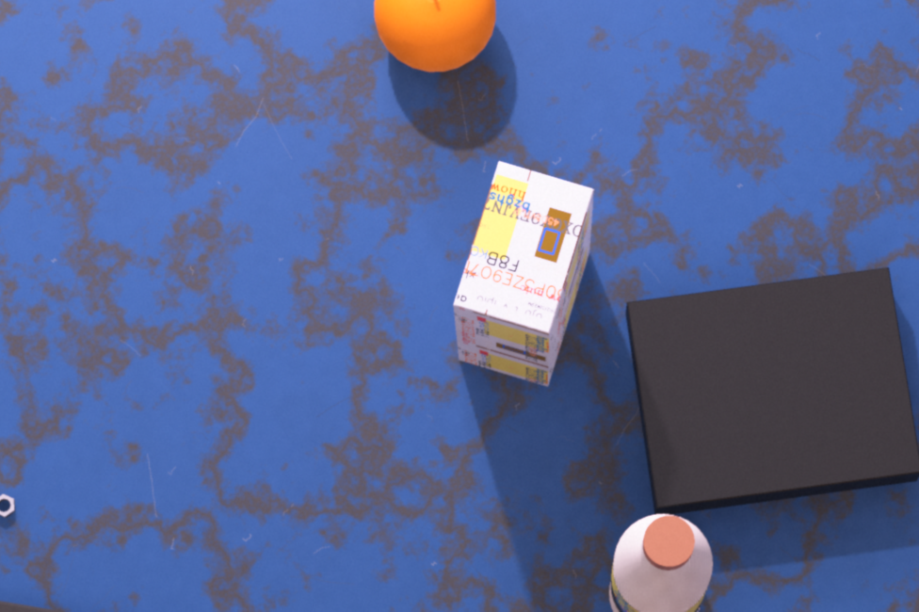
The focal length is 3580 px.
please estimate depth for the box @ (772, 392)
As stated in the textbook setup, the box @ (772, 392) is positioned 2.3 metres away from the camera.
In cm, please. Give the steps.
Depth ≈ 230.0 cm (your figure)
There's nothing to calculate: the depth is 230.0 cm.
